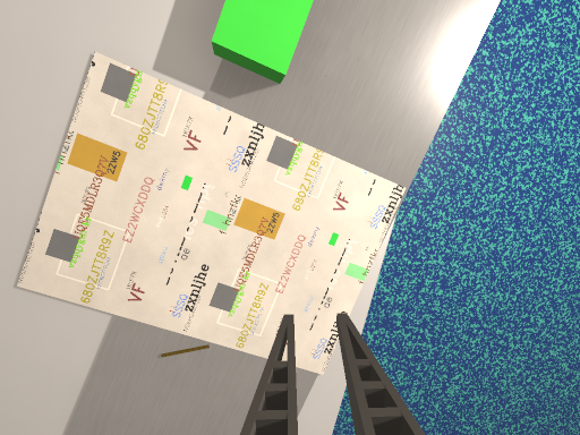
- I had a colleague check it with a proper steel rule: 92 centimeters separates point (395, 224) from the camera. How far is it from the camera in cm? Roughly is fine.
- 92 centimeters
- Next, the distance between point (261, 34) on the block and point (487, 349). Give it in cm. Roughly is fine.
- about 114 centimeters
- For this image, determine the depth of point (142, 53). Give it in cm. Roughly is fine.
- about 24 centimeters
